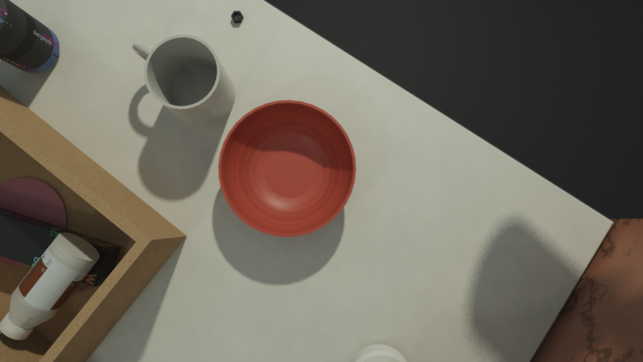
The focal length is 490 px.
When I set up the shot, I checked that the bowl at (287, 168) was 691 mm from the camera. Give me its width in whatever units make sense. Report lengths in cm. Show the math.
Depth = 69.1 cm, as given
Opposite edges: (218, 168), (355, 168)
Apparent size = 355 − 218 = 137 px
Physical size = depth × apparent size / focal length = 69.1 × 137 / 490 = 19.3 cm
